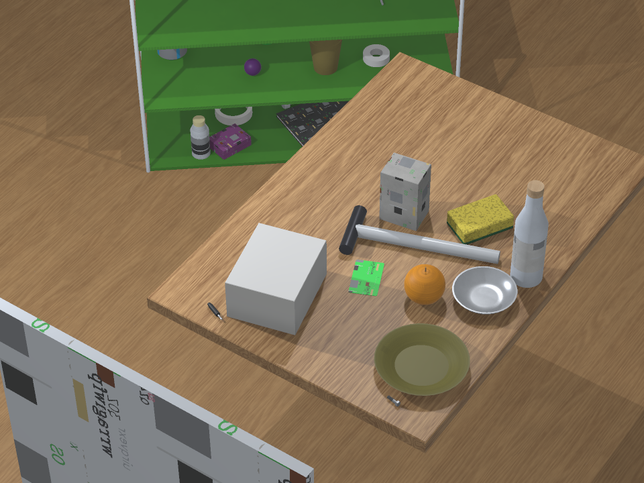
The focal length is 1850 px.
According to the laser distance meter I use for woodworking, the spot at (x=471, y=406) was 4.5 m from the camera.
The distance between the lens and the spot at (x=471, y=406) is 4.5 m.
